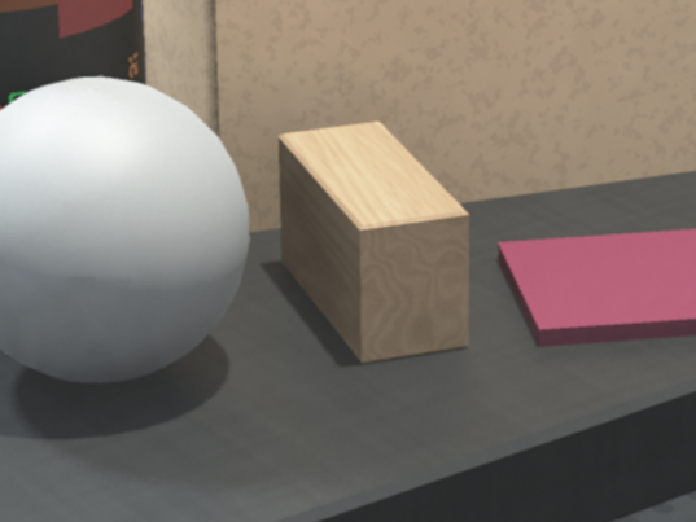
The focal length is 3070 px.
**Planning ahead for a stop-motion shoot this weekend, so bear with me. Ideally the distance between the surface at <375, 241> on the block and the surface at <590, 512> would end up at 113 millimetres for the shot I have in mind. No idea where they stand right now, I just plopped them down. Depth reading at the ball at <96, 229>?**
Roughly 640 millimetres.

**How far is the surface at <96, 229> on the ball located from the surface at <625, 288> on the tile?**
Roughly 138 millimetres.

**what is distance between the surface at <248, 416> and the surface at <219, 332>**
Roughly 44 millimetres.

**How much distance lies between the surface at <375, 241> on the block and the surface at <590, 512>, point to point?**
Roughly 76 millimetres.

